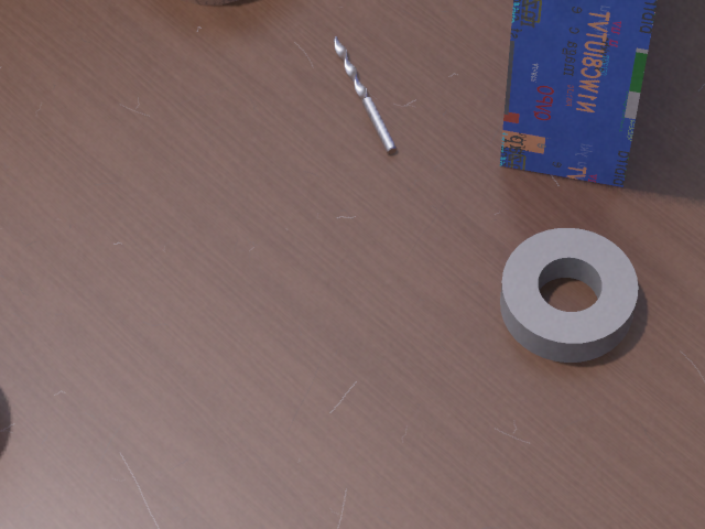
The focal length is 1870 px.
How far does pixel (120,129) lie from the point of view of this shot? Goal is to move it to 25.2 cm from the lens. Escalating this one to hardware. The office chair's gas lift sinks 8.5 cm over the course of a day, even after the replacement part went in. Approx. 101 cm.
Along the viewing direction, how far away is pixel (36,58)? Approx. 103.7 cm.
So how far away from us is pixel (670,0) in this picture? Approx. 105.1 cm.
